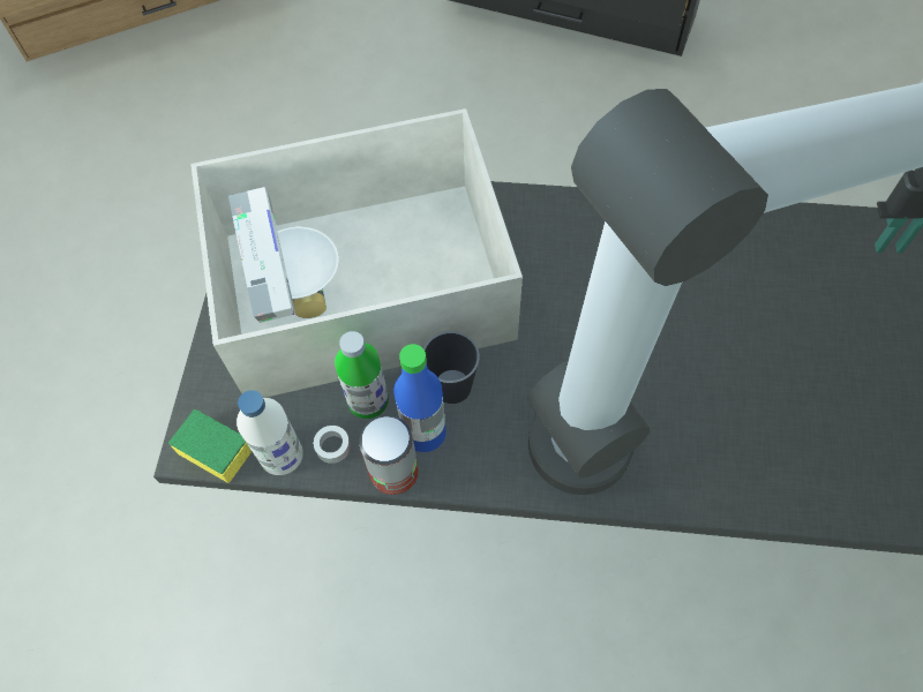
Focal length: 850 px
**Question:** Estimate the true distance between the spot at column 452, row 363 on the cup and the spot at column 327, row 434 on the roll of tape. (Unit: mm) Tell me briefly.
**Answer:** ~201 millimeters

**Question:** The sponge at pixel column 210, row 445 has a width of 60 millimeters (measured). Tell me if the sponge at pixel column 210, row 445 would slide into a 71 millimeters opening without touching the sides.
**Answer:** yes

